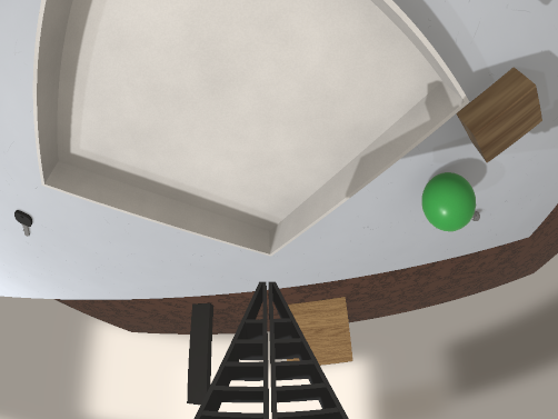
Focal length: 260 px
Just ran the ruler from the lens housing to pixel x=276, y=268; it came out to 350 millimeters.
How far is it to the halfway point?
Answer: 175 millimeters
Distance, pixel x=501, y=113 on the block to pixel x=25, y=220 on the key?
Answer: 495 millimeters
